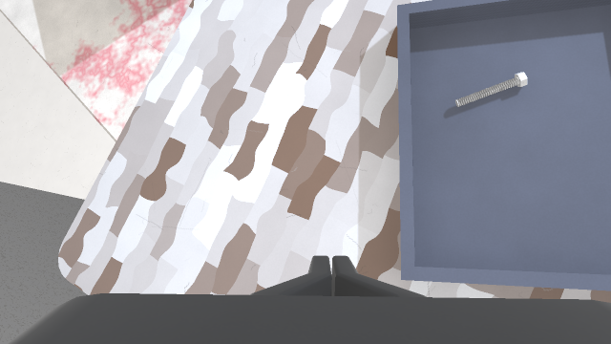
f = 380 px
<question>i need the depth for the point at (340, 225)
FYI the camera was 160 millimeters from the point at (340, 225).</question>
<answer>160 millimeters</answer>
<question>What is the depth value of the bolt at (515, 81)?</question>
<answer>148 millimeters</answer>
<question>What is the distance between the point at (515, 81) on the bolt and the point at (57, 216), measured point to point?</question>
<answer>745 millimeters</answer>
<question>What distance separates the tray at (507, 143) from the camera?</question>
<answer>147 millimeters</answer>
